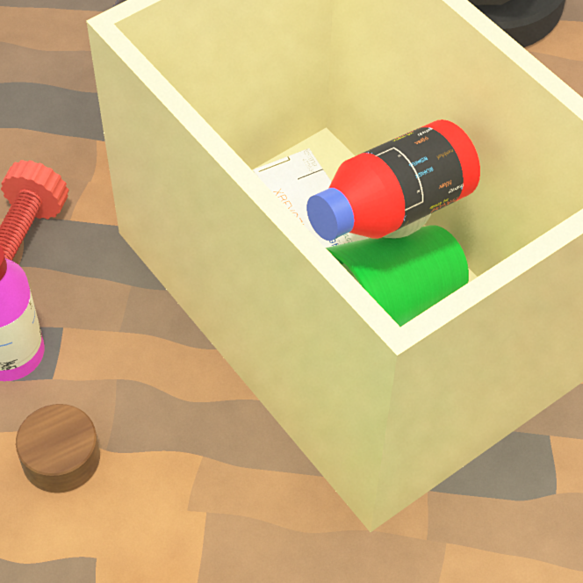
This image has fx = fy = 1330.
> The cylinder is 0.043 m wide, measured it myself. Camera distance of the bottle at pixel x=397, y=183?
0.676 m
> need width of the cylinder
0.043 m
